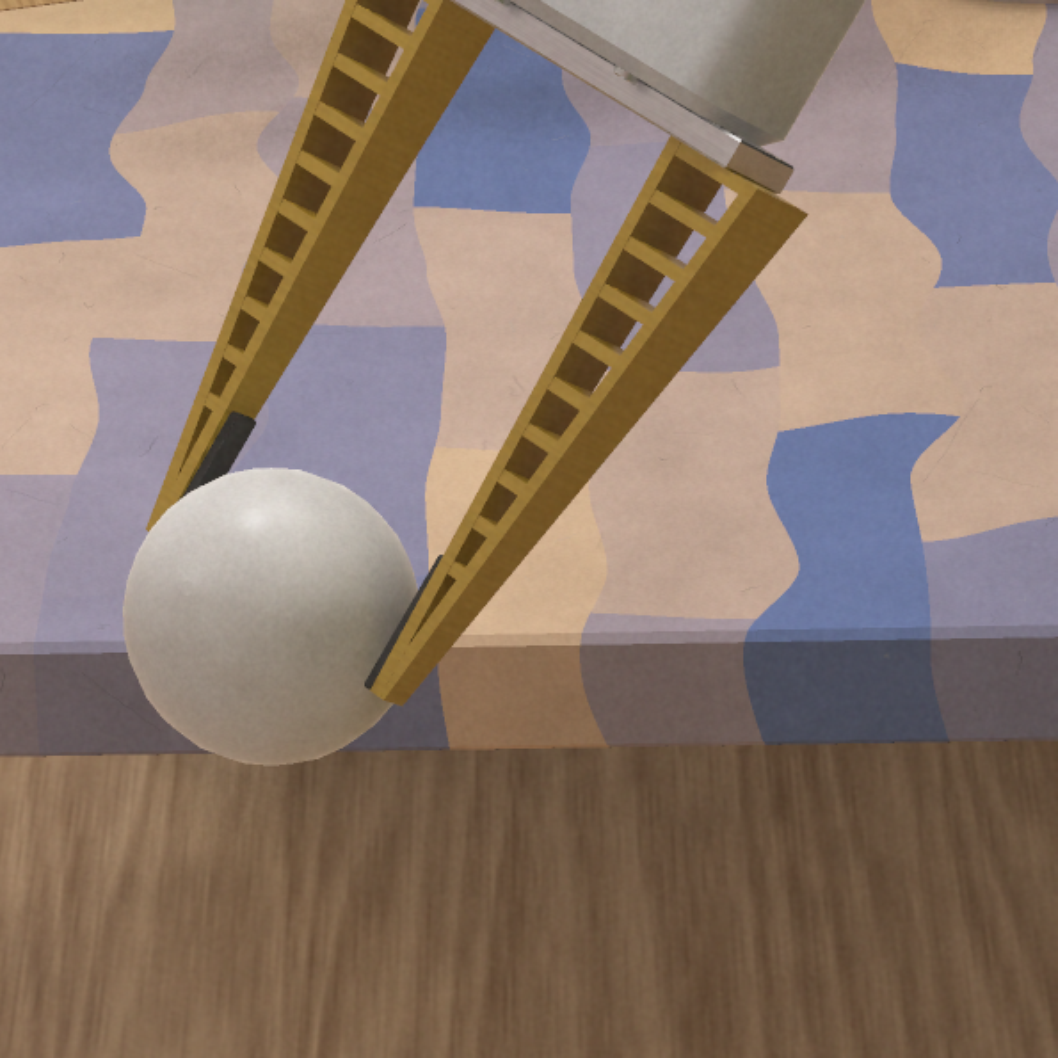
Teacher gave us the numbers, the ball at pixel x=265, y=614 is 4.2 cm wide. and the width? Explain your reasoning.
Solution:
Real size ≈ 4.2 cm (given)
No estimate is needed, so the answer is 4.2 cm.
